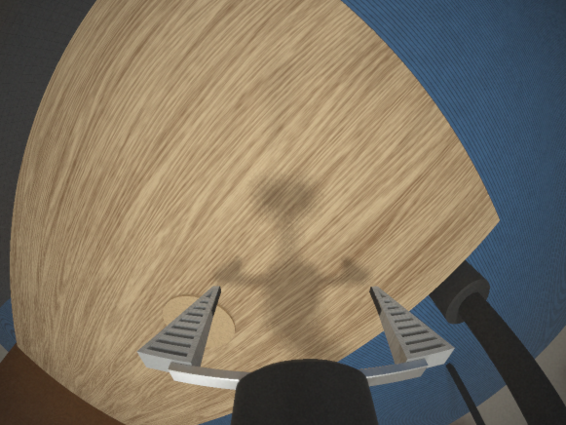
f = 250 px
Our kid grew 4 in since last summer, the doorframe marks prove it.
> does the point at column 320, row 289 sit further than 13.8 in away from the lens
Nope
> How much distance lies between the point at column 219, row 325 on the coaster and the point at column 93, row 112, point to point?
12 in
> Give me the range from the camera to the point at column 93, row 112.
8.2 in
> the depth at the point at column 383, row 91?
8.3 in
